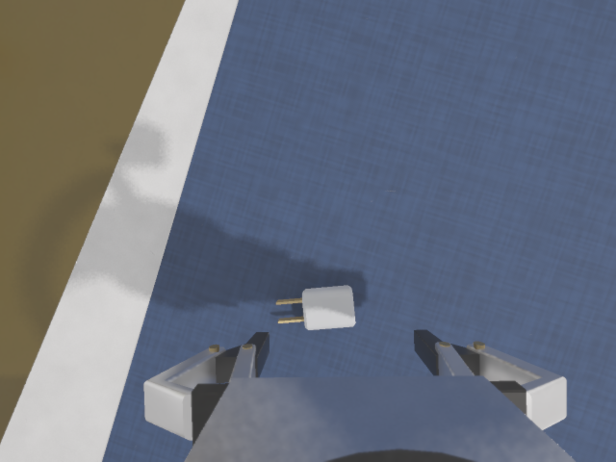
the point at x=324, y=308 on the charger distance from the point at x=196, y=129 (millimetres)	155
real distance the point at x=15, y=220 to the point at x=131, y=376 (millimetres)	1016
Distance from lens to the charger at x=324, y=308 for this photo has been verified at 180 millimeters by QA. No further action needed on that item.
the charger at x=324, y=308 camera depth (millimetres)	180
